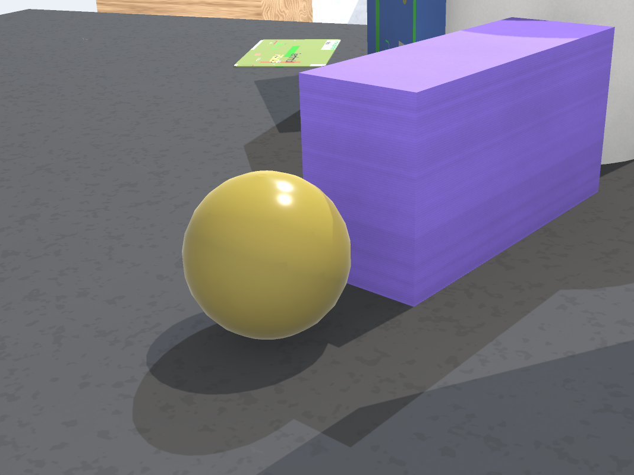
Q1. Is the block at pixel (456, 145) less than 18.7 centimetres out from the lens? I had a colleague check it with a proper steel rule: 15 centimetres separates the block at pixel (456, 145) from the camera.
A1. yes

